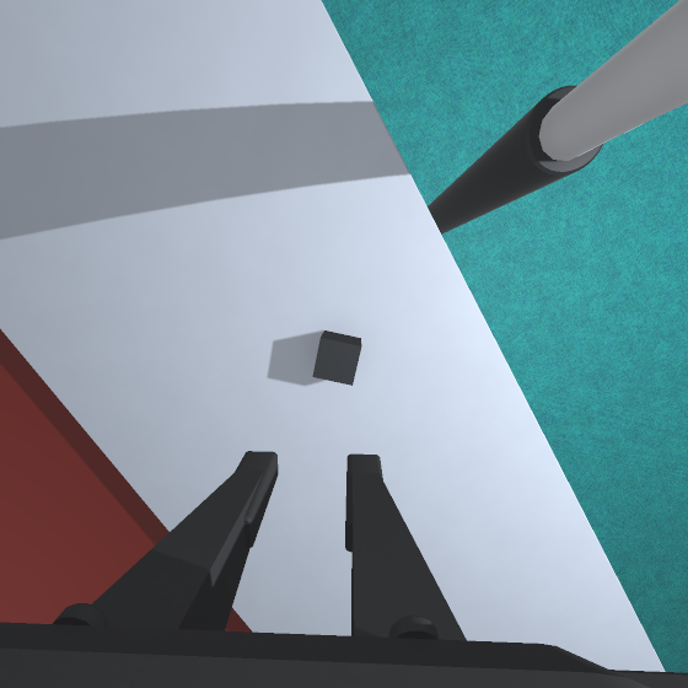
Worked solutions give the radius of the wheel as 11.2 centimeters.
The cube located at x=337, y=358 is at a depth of 37.8 centimeters.
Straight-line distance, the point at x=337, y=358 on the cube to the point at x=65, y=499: 51.6 centimeters.
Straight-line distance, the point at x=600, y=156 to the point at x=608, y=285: 44.4 centimeters.
